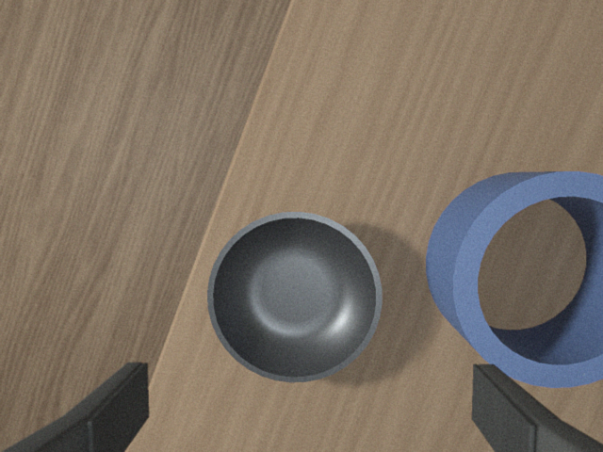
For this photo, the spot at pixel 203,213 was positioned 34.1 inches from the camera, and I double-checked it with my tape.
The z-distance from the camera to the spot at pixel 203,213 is 34.1 inches.
